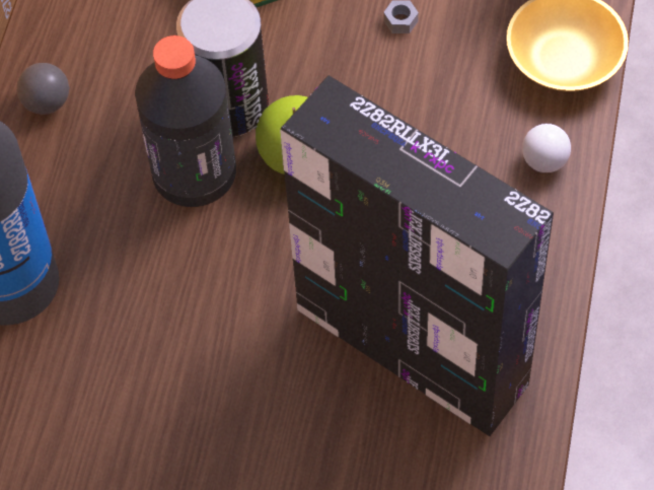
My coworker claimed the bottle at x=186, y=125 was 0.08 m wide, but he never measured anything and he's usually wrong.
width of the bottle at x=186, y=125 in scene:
0.07 m.
